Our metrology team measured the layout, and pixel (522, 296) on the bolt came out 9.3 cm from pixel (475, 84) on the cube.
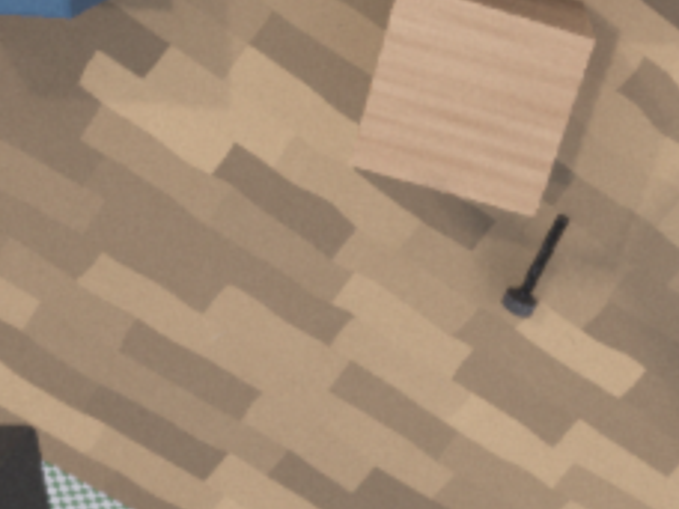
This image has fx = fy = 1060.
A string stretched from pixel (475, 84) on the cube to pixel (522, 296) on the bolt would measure 9.3 cm.
